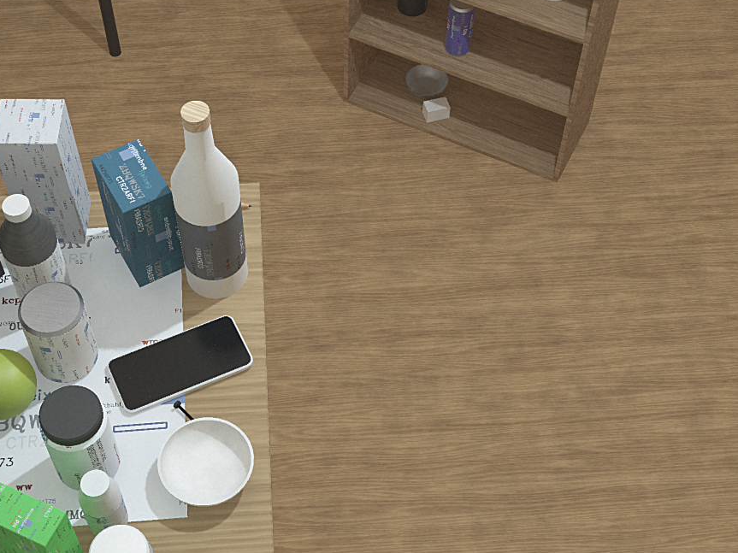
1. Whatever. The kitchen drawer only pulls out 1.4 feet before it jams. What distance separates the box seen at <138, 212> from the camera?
4.7 feet
